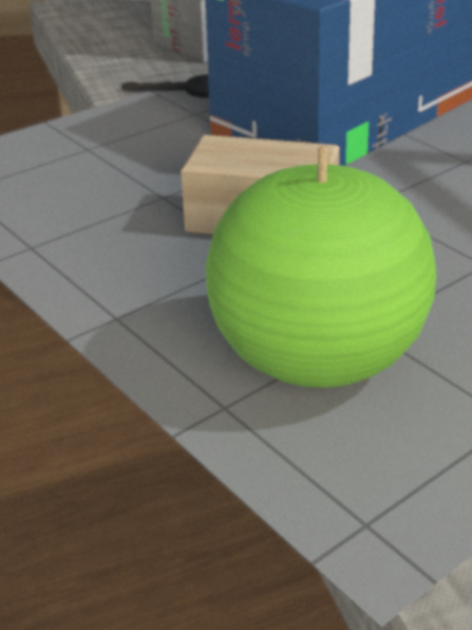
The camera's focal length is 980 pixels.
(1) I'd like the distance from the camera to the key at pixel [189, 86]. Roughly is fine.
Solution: ~47 centimeters
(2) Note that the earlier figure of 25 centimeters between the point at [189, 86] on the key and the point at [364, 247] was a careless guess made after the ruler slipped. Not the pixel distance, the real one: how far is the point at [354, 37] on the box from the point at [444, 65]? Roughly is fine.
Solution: ~7 centimeters
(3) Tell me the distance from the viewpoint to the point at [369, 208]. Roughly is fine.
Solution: ~26 centimeters
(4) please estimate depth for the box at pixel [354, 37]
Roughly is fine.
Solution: ~37 centimeters
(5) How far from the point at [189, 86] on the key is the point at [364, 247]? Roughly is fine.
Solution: ~24 centimeters
